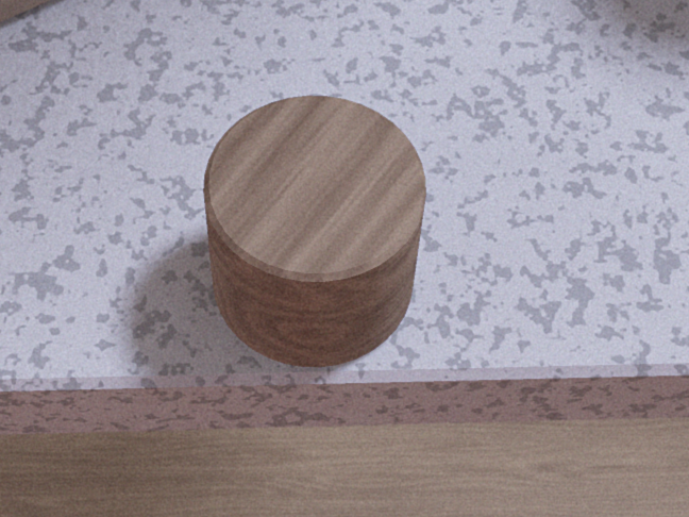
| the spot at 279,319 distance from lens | 29.7 centimetres |
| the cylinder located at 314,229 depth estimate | 28.6 centimetres |
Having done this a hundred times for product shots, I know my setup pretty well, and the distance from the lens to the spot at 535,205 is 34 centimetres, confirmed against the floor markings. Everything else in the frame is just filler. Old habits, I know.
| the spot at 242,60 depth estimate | 36 centimetres |
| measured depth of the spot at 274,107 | 30.2 centimetres |
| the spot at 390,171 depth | 29.5 centimetres |
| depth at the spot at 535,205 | 34 centimetres |
